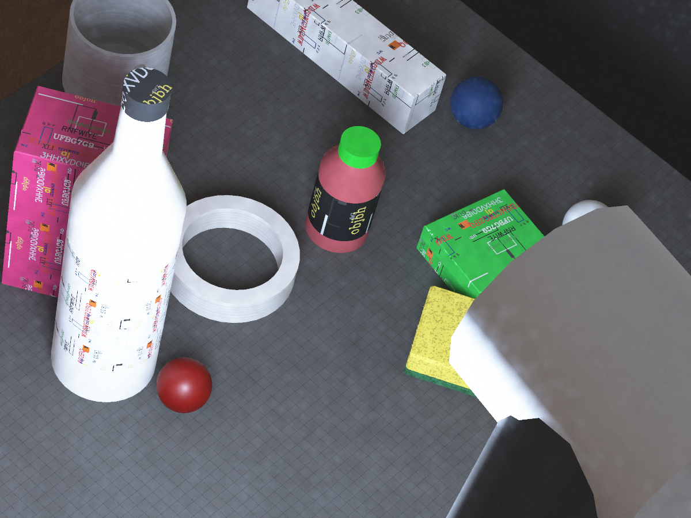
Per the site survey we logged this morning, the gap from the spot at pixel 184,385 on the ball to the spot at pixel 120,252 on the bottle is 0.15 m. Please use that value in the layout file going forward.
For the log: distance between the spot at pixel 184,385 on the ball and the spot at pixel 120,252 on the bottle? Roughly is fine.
0.15 m
